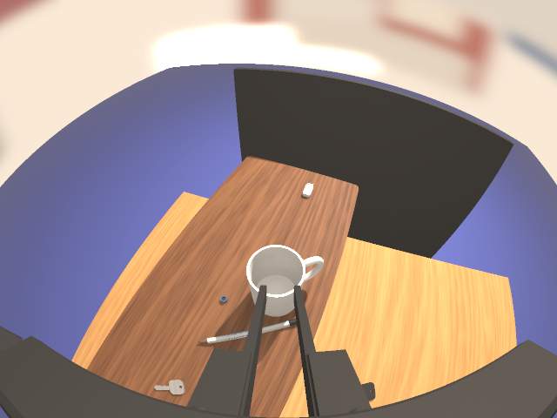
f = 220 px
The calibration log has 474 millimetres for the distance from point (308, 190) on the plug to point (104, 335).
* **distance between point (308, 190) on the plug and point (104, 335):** 474 millimetres
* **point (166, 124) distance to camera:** 2043 millimetres
